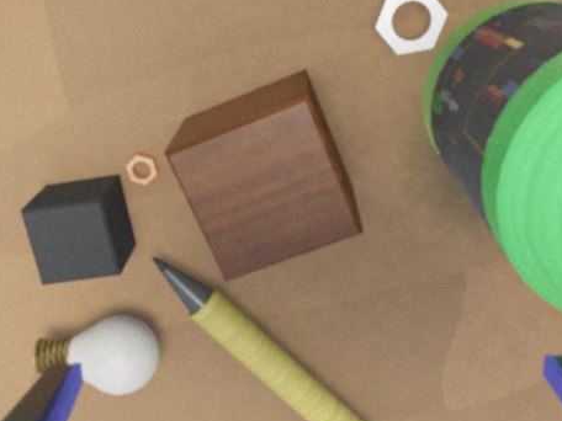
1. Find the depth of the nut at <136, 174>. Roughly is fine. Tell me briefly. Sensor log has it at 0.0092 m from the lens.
That 0.0092 m doesn't fit this picture. I'd estimate 0.25 m.
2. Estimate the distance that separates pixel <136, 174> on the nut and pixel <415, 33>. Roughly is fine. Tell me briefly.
It comes to 0.11 m.
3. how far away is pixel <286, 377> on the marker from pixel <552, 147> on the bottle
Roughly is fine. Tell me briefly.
About 0.15 m, straight-line.
